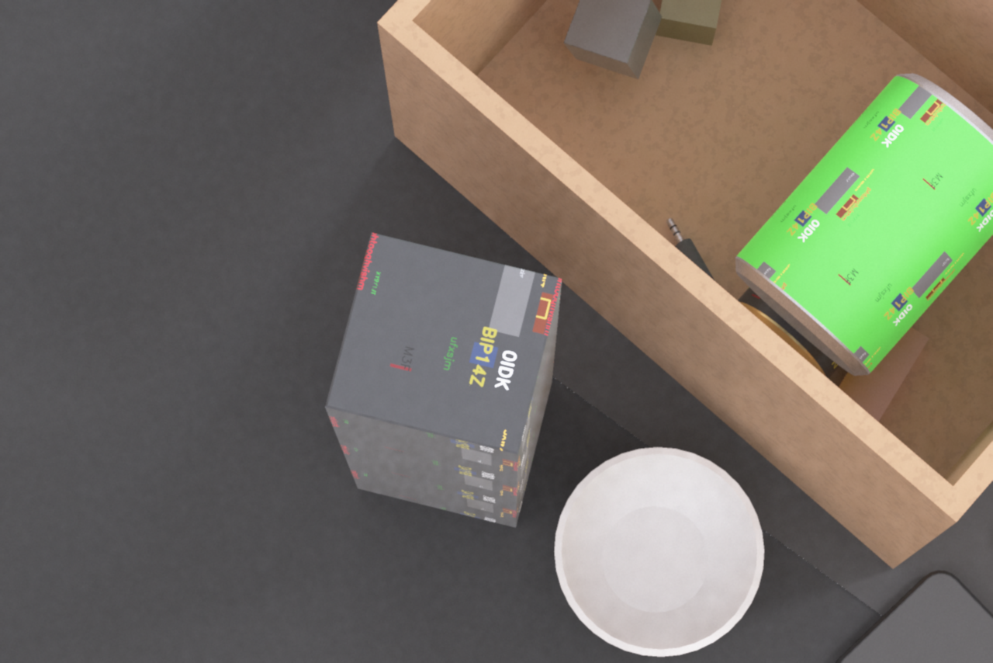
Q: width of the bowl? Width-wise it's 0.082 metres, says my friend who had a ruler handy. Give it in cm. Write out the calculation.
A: True size: about 8.2 cm (from the question)
No estimate is needed, so the answer is 8.2 cm.
